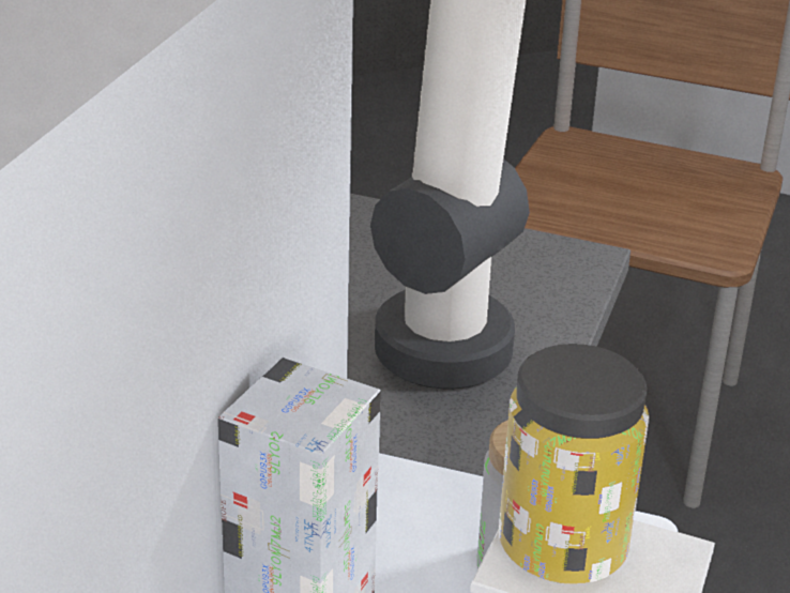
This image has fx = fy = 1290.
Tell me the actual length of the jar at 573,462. 12.7 cm
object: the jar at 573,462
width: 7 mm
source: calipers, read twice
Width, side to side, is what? It looks closer to 7 cm, so I'd double-check that 7 mm.
